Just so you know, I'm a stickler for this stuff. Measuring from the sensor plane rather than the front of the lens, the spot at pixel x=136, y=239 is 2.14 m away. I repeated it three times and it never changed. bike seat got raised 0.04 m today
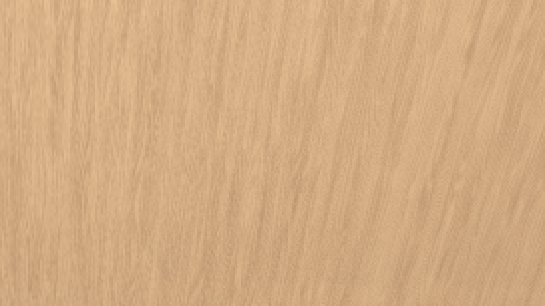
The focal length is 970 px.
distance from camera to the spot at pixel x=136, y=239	2.14 m.
